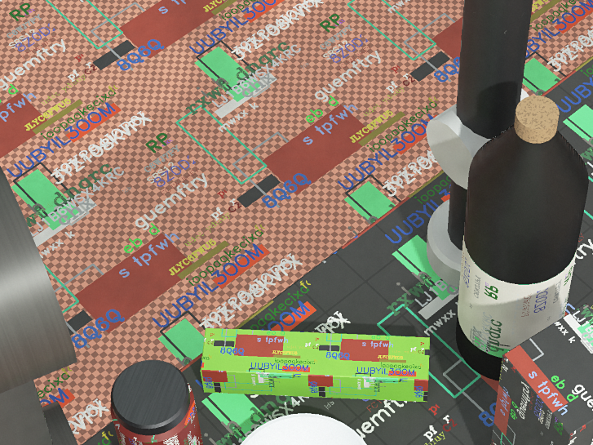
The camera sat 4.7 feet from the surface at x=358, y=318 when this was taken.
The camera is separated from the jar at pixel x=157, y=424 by 4.1 feet.
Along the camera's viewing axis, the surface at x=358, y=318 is 4.7 feet out.
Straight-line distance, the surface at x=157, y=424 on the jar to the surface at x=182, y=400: 0.1 feet.
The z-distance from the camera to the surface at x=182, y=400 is 4.2 feet.
